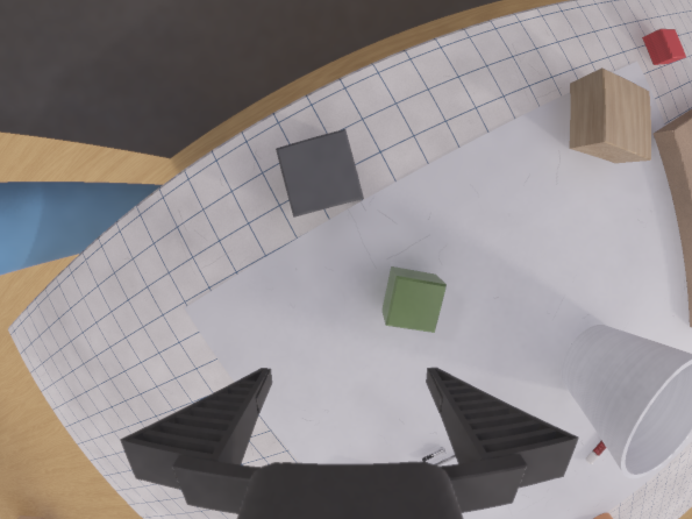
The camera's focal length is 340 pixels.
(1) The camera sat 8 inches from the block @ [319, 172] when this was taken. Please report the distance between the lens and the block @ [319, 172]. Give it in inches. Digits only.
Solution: 8
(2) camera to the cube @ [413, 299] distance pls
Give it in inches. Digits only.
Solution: 9
